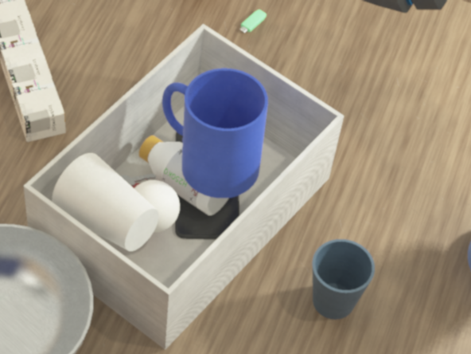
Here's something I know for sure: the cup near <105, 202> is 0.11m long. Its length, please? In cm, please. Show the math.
Real span = 11.0 cm (given)
Answer: 11.0 cm
